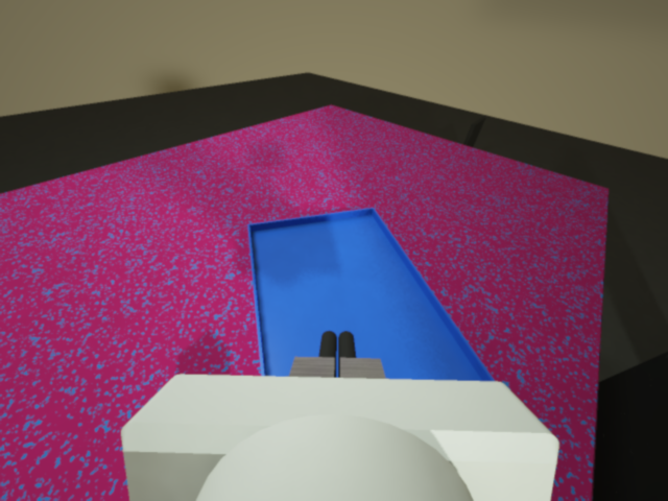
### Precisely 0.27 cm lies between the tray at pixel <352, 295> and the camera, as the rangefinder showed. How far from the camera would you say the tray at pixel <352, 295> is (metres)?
I think there's been a mix-up: it looks like 0.27m, not 0.27 cm.

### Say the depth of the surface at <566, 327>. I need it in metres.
I'd estimate 0.26m.

